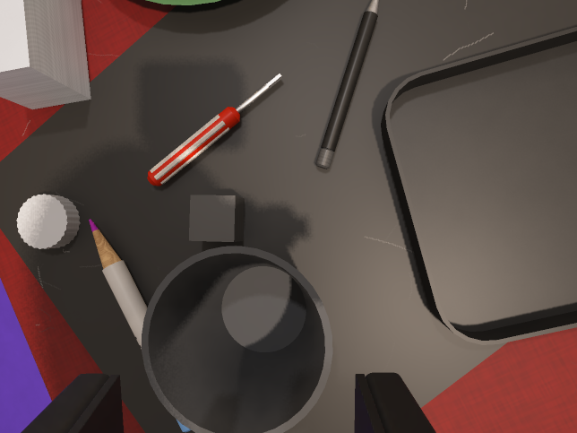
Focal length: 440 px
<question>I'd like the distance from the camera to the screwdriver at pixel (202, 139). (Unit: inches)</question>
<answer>I'd estimate 10 inches.</answer>
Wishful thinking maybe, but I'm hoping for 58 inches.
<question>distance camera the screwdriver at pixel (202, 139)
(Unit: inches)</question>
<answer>Approximately 10 inches.</answer>
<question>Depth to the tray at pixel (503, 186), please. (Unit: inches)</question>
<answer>Roughly 9.6 inches.</answer>
